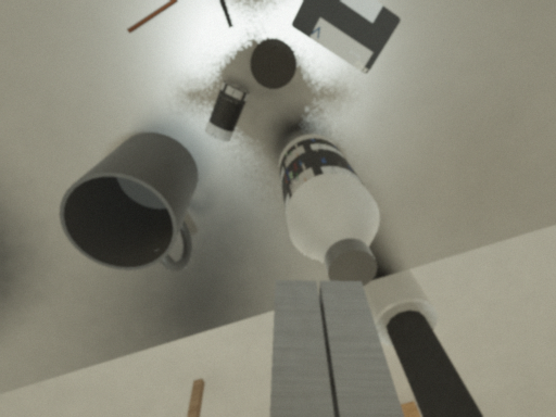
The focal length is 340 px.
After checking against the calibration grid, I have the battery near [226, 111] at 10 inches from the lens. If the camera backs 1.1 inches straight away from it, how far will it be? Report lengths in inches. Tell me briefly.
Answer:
It works out to 11.1 inches.
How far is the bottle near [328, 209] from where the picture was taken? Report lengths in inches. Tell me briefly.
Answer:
The z-distance from the camera to the bottle near [328, 209] is 7.4 inches.
